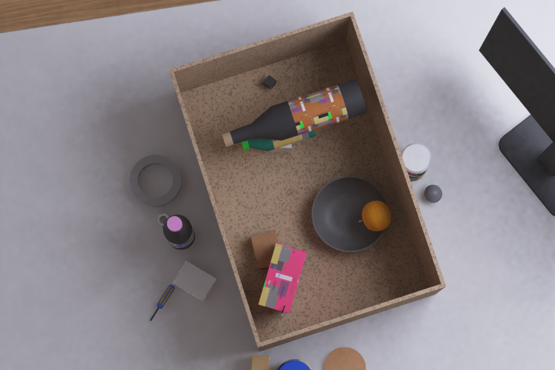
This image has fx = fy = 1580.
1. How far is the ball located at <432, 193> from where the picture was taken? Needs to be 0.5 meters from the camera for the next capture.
3.41 meters
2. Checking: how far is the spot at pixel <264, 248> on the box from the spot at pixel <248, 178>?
0.16 meters
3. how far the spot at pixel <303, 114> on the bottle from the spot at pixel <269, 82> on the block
0.22 meters
